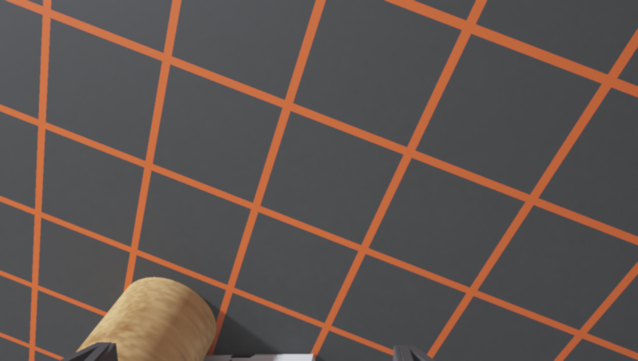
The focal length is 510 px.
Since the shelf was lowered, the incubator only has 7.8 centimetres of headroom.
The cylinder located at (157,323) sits 18.9 centimetres from the camera.
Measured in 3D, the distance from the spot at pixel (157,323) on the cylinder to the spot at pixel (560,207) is 14.6 centimetres.
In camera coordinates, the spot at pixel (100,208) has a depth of 19.8 centimetres.
